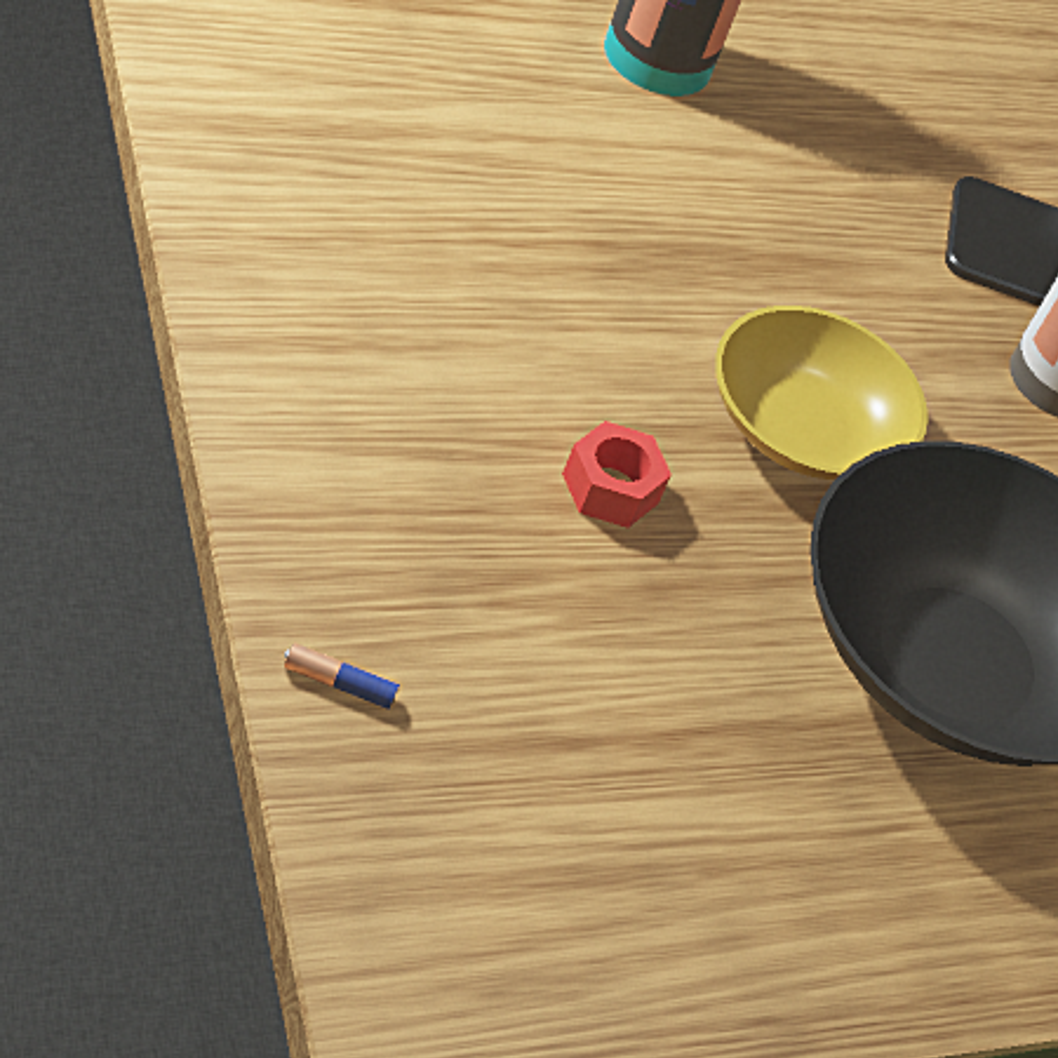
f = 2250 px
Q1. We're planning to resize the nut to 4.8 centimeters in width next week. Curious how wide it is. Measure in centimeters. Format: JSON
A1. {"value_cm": 4.2}

